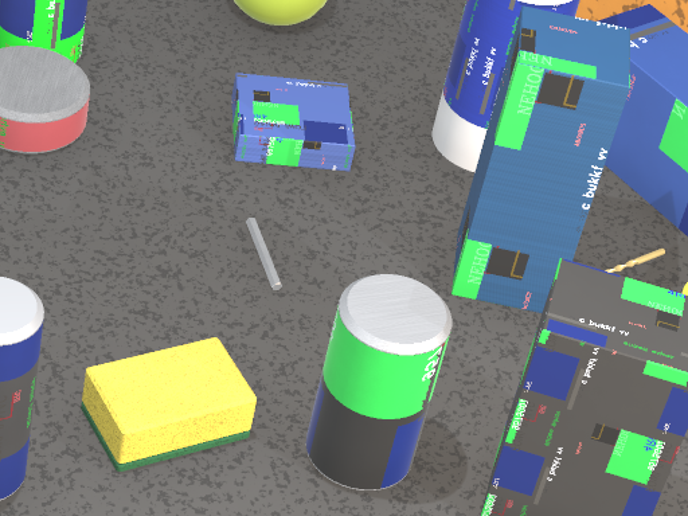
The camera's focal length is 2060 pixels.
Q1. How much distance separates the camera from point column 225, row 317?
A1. The range from the camera to point column 225, row 317 is 132.3 centimetres.

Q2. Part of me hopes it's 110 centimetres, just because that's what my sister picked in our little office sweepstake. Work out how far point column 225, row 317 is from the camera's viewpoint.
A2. Measured from the camera, point column 225, row 317 is 132.3 centimetres away.

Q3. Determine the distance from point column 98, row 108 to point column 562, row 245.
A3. As the crow flies, point column 98, row 108 to point column 562, row 245 is 35.3 centimetres.

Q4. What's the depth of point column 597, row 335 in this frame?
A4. The range from the camera to point column 597, row 335 is 112.9 centimetres.

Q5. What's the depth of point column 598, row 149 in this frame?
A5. The distance between the lens and point column 598, row 149 is 128.9 centimetres.

